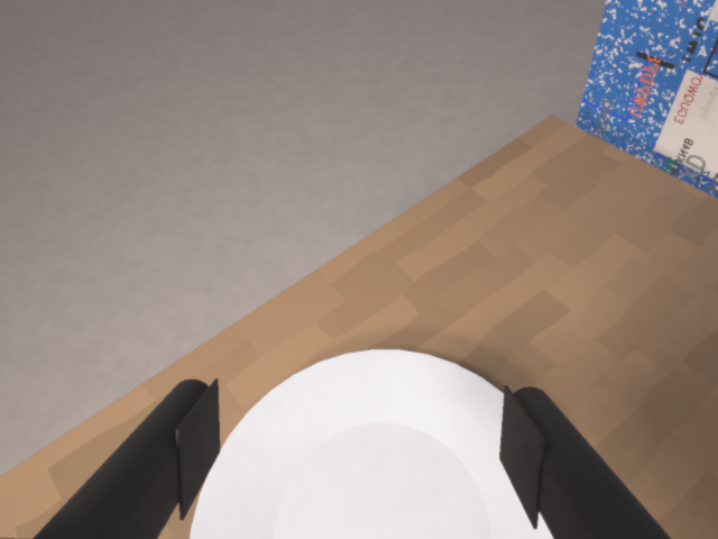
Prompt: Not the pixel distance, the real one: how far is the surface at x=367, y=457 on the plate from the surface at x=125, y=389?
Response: It comes to 127.7 centimeters.

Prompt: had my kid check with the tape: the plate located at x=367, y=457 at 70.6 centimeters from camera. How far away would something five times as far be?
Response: That would be 353 centimeters.

